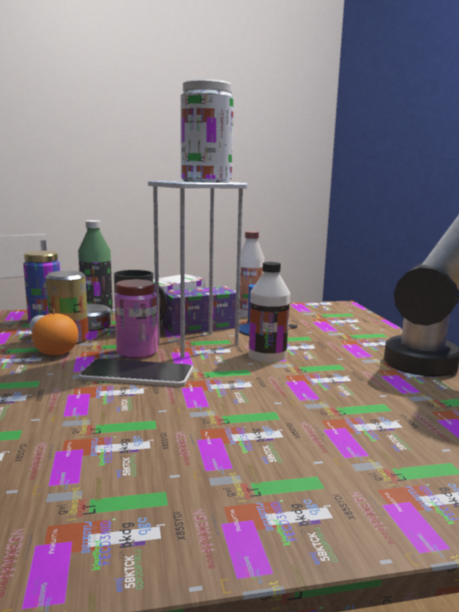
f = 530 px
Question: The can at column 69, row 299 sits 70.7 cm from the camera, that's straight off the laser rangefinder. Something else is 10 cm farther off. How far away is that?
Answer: 80.7 cm.

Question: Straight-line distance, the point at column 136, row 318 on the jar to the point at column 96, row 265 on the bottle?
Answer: Roughly 21.3 cm.

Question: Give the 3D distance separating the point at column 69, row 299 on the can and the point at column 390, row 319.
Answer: Roughly 266.9 cm.

